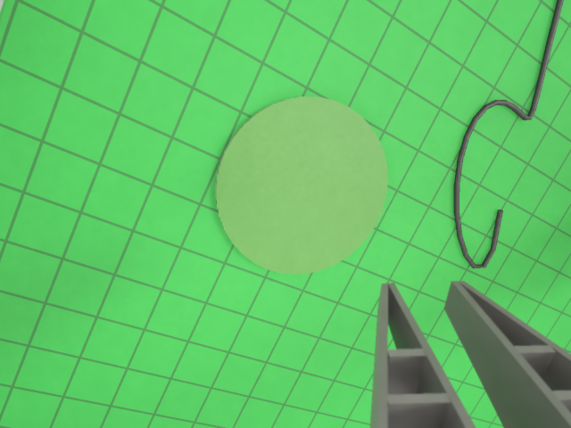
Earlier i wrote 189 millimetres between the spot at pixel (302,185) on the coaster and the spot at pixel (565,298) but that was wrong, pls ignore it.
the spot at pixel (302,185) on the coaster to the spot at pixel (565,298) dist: 229 millimetres
